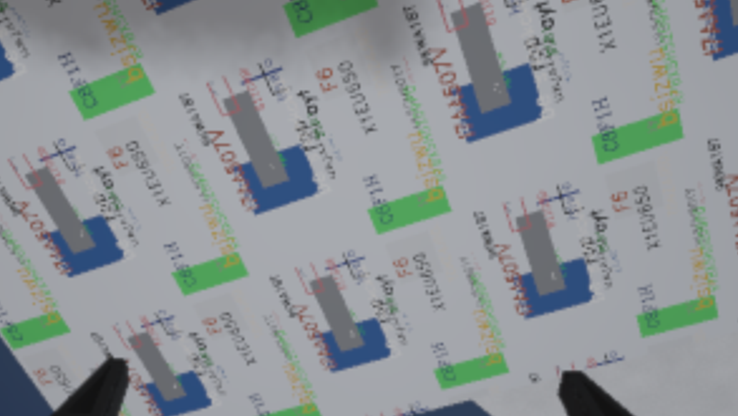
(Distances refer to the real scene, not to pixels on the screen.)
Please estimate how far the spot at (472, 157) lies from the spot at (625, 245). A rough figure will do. 6 cm
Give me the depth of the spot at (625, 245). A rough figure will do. 23 cm
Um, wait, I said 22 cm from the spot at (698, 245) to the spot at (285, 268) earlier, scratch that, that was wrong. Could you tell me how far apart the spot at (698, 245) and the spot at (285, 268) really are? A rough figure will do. 14 cm
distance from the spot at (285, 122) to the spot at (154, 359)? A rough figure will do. 11 cm
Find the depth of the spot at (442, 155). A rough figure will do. 20 cm
